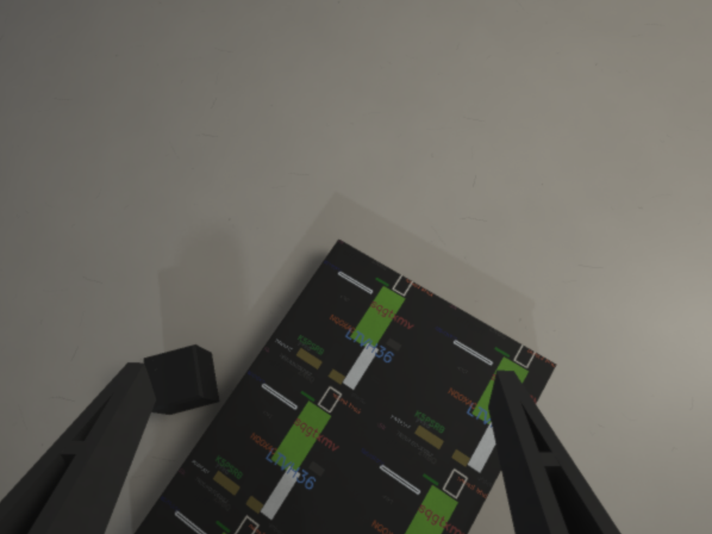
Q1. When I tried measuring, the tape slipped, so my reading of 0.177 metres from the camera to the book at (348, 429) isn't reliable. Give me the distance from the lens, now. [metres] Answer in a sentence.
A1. Seen from the camera, the book at (348, 429) lies at a depth of 0.23 metres.

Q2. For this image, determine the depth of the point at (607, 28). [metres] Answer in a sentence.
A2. The camera is separated from the point at (607, 28) by 0.316 metres.

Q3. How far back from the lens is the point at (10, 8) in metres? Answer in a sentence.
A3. In camera coordinates, the point at (10, 8) has a depth of 0.358 metres.

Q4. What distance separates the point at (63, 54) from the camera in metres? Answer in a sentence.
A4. The range from the camera to the point at (63, 54) is 0.341 metres.

